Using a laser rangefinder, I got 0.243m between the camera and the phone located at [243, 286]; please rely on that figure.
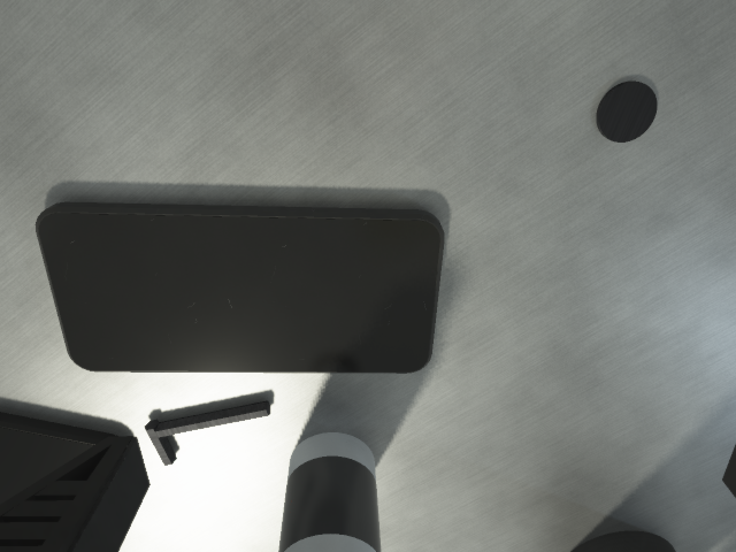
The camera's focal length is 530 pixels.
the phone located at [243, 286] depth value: 0.243m
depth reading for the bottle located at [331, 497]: 0.257m
